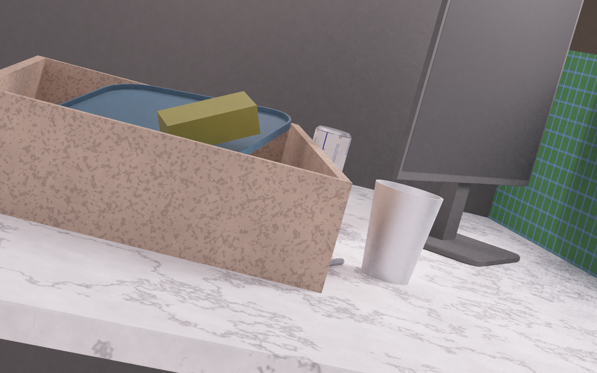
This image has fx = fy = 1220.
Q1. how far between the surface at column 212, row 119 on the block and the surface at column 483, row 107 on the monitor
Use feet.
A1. 1.7

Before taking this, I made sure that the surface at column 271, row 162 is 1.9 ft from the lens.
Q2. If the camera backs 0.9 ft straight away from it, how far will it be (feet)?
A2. 2.8

